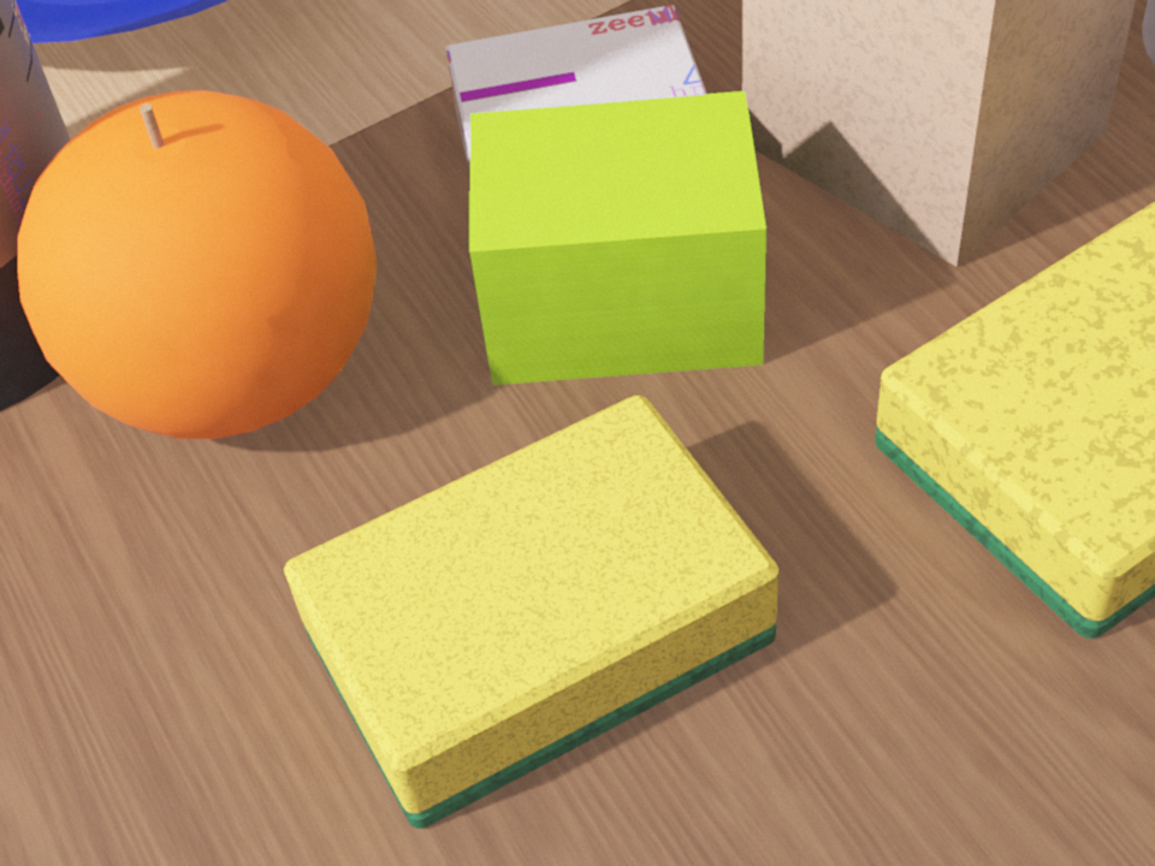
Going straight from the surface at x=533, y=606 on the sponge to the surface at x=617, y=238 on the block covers 8.8 cm.
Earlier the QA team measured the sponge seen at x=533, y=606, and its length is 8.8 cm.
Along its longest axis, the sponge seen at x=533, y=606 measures 8.8 cm.
